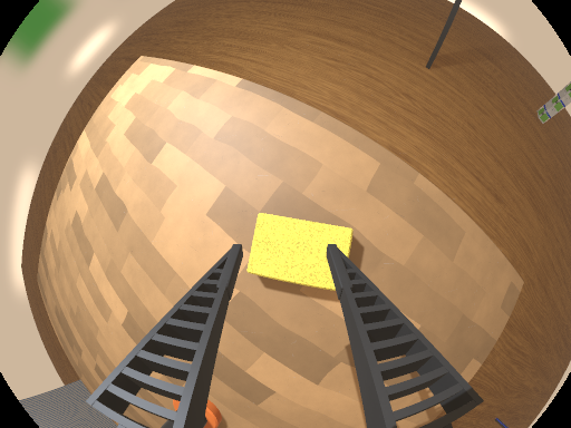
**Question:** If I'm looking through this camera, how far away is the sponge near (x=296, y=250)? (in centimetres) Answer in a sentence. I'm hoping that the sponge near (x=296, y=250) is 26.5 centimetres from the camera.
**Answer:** The camera is separated from the sponge near (x=296, y=250) by 21.6 centimetres.

